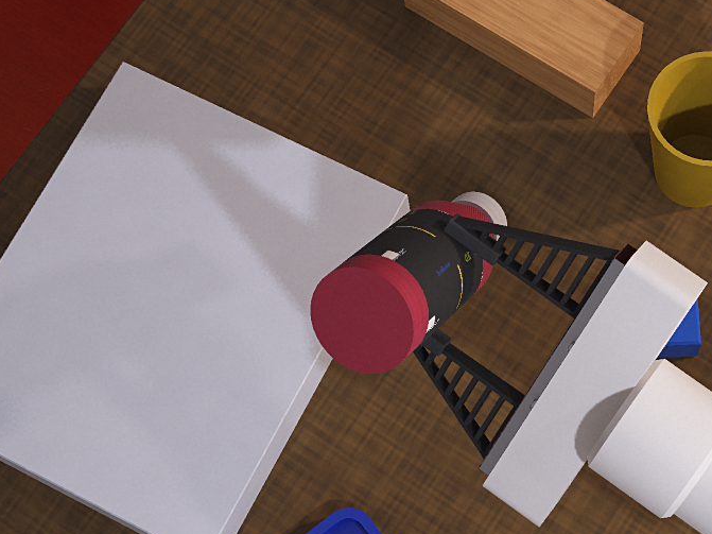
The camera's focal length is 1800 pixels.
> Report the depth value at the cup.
Approx. 101.8 centimeters
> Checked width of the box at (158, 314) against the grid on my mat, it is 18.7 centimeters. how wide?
18.7 centimeters
